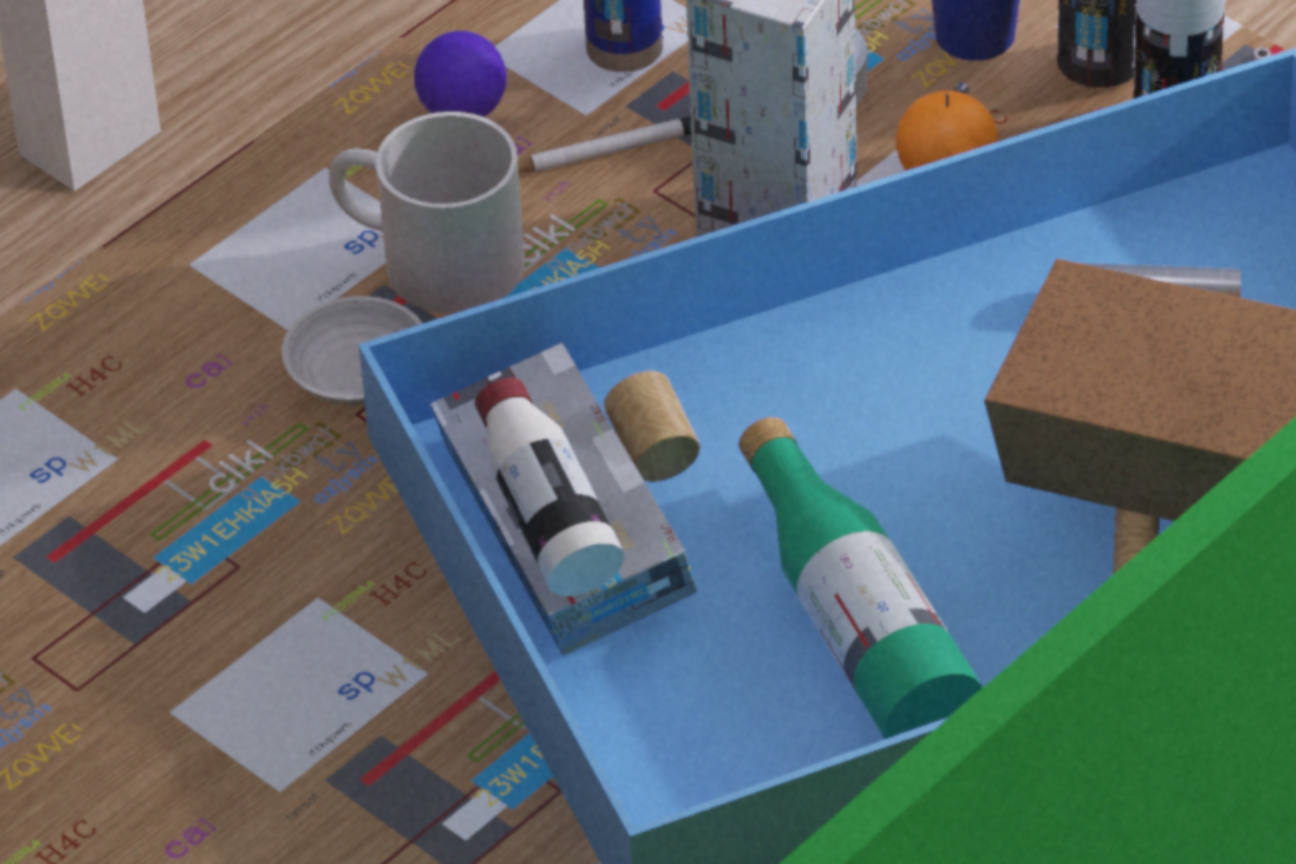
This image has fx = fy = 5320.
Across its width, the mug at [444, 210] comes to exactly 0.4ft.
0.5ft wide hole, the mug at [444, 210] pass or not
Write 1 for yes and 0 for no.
1

